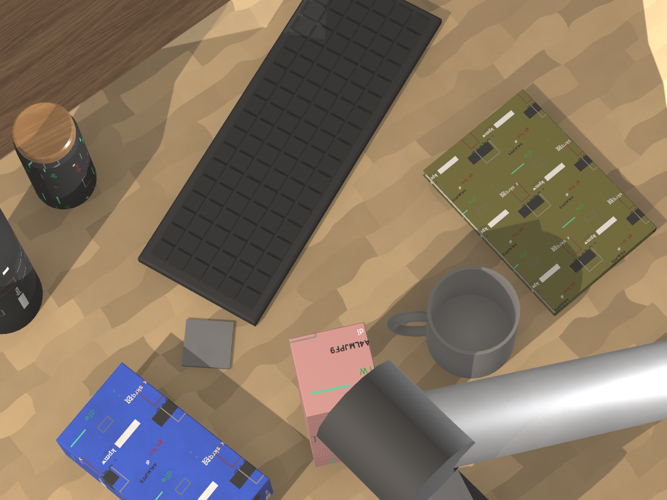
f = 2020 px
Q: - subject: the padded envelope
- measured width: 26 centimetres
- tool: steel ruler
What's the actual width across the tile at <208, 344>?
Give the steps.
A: Distance from the camera ~ 190.0 cm
Edges: (184, 342), (231, 345)
Size in the image = sqrt((231 - 184)**2 + (345 - 342)**2) = 47 px
True size = distance from the camera * size in the image / focal length = 190.0 * 47 / 2020 = 4.4 cm
